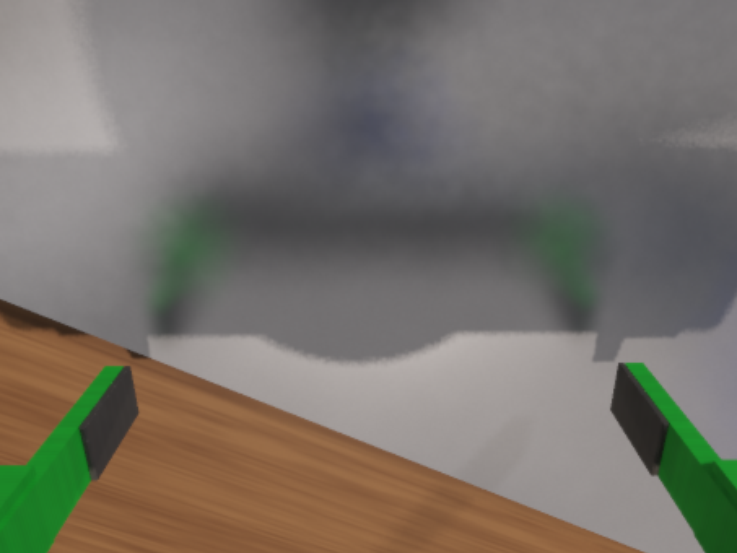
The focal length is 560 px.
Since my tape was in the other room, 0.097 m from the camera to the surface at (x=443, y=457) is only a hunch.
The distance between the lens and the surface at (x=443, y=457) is 0.144 m.
